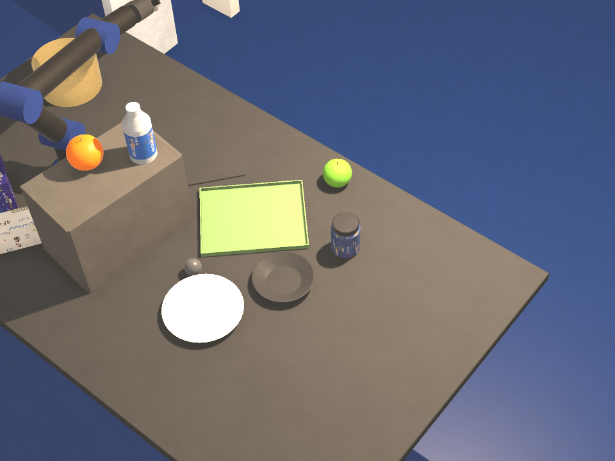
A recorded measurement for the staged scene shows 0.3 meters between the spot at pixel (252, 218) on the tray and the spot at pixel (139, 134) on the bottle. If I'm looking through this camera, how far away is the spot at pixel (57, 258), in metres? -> 1.77 meters
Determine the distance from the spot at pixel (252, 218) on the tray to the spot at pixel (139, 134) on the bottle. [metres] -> 0.3 meters
